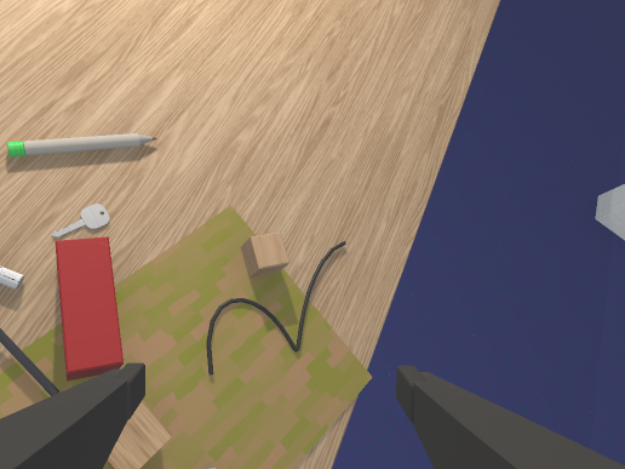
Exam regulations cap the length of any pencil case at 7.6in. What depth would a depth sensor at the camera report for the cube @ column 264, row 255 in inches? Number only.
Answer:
20.3
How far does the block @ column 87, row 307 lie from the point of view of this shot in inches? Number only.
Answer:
15.6
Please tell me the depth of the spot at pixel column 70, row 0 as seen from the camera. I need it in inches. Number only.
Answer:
22.2
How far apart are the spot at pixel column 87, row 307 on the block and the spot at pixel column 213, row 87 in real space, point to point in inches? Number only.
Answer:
12.8
